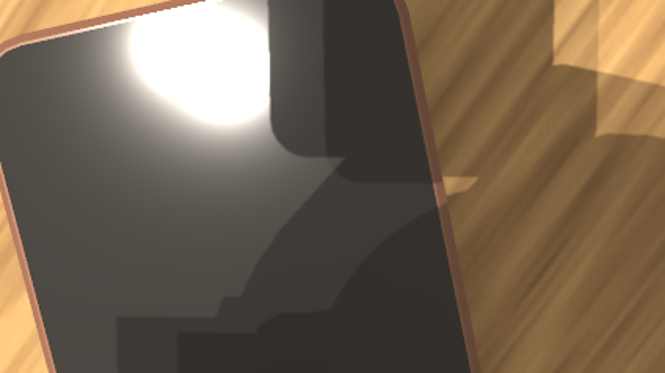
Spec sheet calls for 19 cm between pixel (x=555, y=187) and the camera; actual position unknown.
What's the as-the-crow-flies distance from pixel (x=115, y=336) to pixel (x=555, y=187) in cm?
8
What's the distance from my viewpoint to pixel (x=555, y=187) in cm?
15
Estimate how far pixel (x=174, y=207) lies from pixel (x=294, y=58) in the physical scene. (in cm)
3
